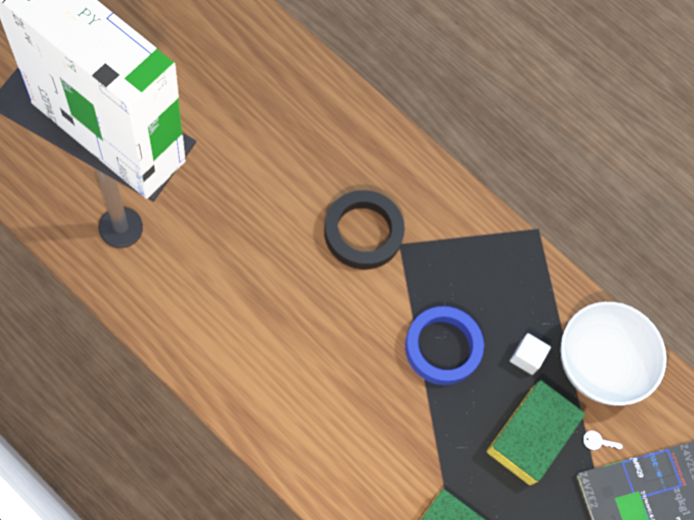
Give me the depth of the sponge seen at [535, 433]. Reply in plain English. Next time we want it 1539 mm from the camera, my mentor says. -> In camera coordinates, the sponge seen at [535, 433] has a depth of 1349 mm.
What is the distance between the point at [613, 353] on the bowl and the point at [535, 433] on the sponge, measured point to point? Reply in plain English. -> Measured point to point, the point at [613, 353] on the bowl and the point at [535, 433] on the sponge are 180 mm apart.
